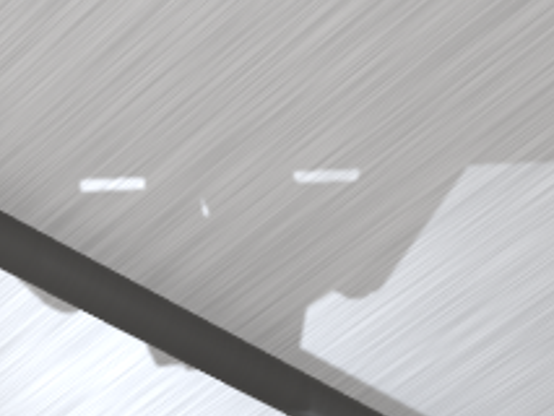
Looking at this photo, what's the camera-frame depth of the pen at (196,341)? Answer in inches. Roughly 4.9 inches
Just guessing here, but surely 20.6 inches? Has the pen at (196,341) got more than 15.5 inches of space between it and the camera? No
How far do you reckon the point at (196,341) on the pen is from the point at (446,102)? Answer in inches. Roughly 2 inches
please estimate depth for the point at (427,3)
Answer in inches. Roughly 4.6 inches
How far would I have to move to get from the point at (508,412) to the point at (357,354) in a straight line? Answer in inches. Roughly 1.3 inches
